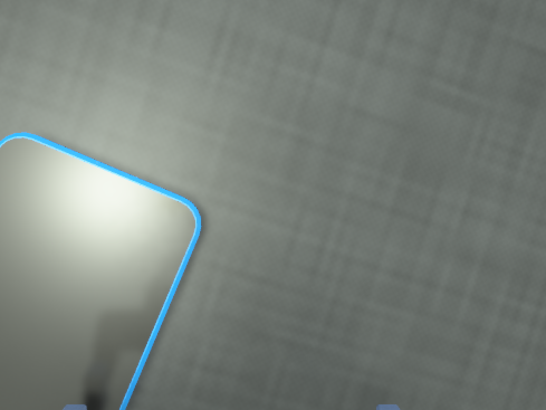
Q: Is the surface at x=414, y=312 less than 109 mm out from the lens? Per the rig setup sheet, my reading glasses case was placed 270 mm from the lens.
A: No
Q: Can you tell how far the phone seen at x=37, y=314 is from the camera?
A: I'd say 127 mm.
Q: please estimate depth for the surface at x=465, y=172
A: The camera is 163 mm from the surface at x=465, y=172.
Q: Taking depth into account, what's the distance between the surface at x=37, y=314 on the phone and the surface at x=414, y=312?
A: Close to 142 mm.
